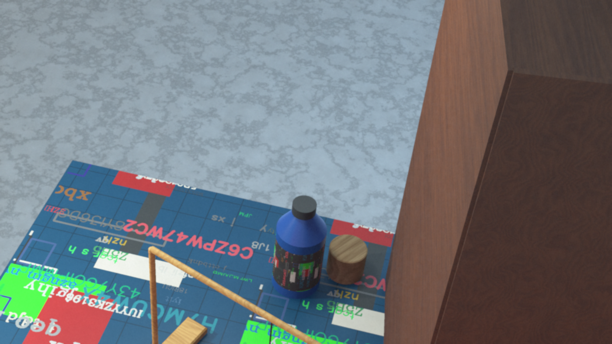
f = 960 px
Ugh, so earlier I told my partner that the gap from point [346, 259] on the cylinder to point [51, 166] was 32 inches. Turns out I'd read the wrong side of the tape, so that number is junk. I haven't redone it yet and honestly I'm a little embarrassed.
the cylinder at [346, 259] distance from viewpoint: 49 inches.
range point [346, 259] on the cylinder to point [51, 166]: 62 inches.
